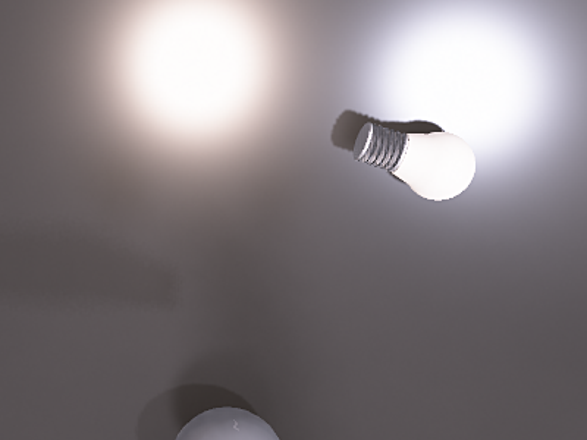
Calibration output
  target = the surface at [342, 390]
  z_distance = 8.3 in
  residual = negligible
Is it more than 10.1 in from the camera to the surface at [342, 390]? No
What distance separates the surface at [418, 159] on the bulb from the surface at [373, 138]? Approximately 0.4 in
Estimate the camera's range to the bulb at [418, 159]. Approximately 6.9 in
